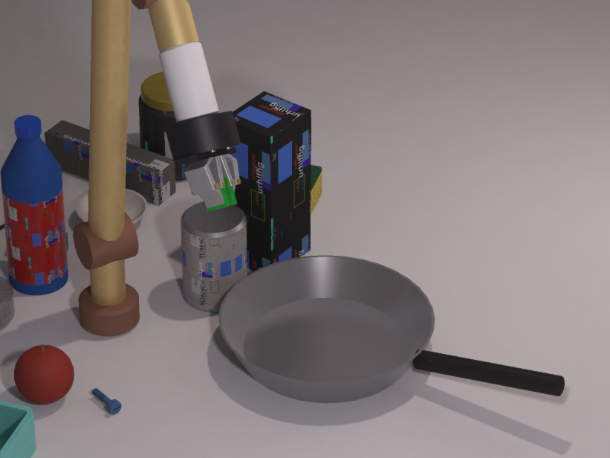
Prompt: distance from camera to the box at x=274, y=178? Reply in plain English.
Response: The depth is 2.72 m.

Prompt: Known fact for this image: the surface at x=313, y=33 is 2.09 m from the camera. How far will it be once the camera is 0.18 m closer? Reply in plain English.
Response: Going by the figure you gave, it's 1.91 m.

